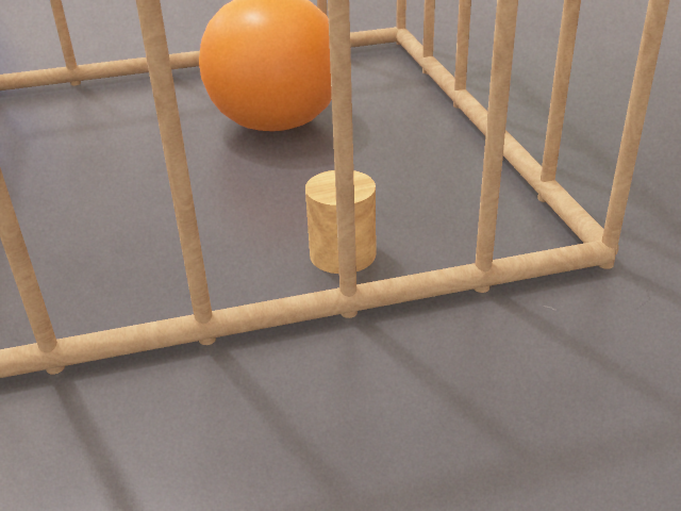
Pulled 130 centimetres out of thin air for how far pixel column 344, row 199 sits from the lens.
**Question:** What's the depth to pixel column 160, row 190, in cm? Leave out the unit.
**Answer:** 35.6

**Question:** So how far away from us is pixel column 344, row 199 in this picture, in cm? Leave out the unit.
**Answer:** 24.8

